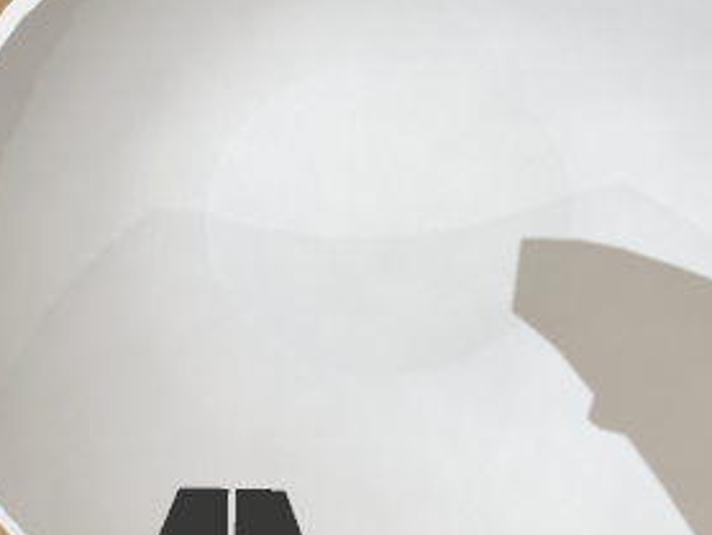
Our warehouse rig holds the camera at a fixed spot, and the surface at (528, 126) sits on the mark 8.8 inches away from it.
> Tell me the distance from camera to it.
Using the given value, 8.8 inches.
